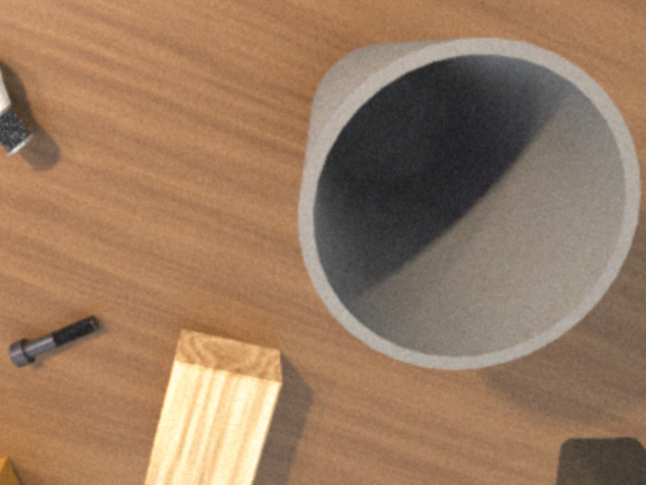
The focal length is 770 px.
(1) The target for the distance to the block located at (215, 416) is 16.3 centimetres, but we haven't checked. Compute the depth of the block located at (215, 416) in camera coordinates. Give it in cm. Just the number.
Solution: 26.2
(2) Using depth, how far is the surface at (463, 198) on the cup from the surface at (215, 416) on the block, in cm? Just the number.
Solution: 11.1
